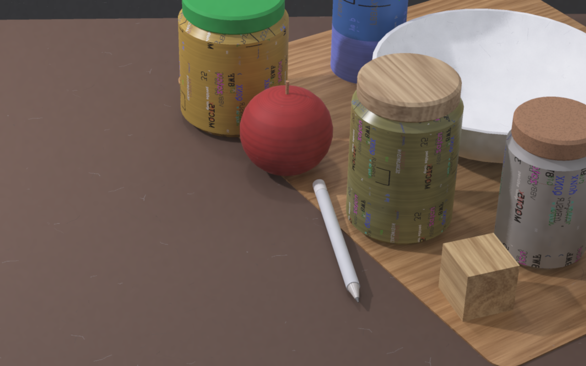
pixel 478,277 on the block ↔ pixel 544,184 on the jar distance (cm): 7.5
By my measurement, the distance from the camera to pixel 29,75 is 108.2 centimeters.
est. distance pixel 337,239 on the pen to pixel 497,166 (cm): 15.6
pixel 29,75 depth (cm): 108.2
